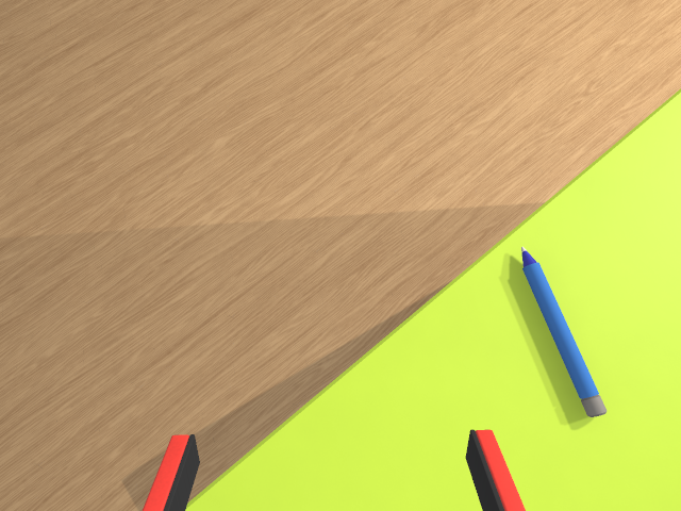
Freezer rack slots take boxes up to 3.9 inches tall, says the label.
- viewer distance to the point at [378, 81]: 49.8 inches.
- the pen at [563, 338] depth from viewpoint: 9.4 inches.
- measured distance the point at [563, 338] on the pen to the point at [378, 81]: 45.5 inches.
